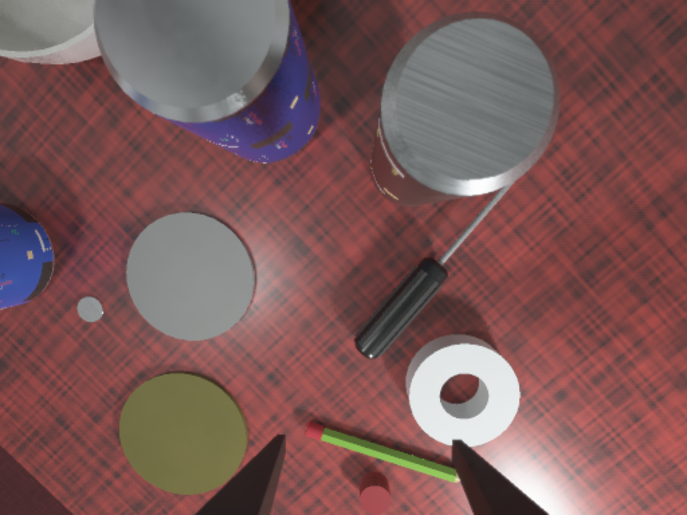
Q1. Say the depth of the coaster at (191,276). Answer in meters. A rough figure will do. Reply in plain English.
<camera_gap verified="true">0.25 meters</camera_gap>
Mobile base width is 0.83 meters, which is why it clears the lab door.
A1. The z-distance from the camera to the coaster at (191,276) is 0.25 meters.

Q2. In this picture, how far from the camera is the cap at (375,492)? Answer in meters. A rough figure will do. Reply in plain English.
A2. The cap at (375,492) sits 0.25 meters from the camera.

